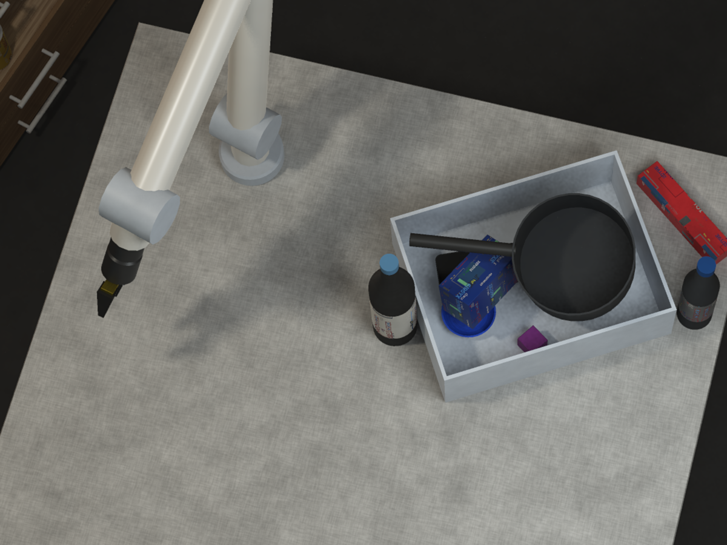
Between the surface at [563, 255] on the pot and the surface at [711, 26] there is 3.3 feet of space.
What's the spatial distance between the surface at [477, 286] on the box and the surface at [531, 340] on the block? 0.4 feet.
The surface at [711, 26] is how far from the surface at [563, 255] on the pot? 3.3 feet.
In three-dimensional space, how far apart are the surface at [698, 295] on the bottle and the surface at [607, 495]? 0.9 feet.
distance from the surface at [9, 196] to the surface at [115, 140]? 2.2 feet.
